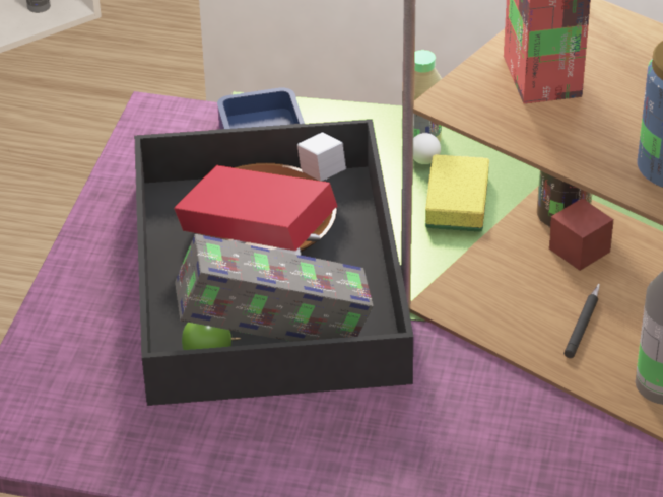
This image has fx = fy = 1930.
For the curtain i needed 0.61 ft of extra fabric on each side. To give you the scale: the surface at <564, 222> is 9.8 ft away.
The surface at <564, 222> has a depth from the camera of 9.8 ft.
